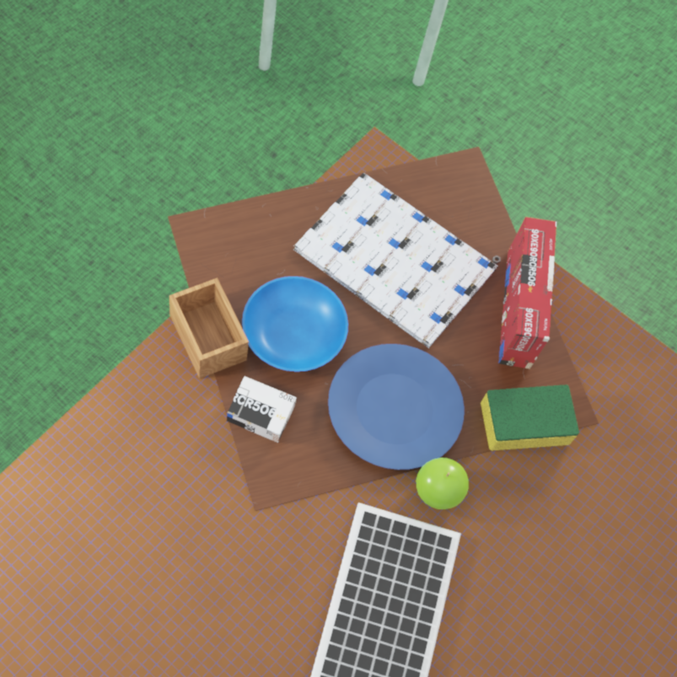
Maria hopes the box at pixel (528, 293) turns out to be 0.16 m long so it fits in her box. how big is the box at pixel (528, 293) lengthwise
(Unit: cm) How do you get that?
Distance from the camera ≈ 151.9 cm
Opposite edges: (522, 366), (534, 219)
Size in the image = √((534 - 522)² + (366 - 219)²) = 147 px
Focal length ≈ 1170 px
True size = distance from the camera · size in the image / focal length = 151.9 · 147 / 1170 = 19.1 cm
